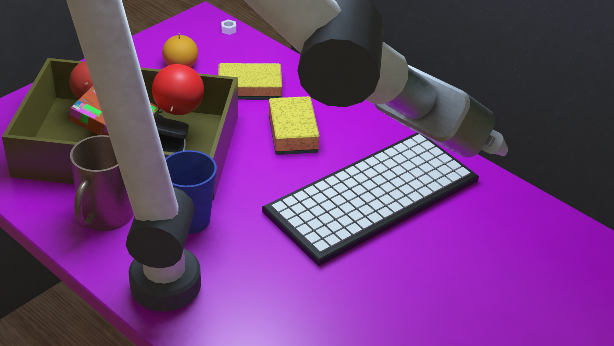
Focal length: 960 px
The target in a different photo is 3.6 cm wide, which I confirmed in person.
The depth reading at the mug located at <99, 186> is 126.6 cm.
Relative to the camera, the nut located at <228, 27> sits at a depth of 170 cm.
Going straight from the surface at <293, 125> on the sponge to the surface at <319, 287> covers 30.3 cm.
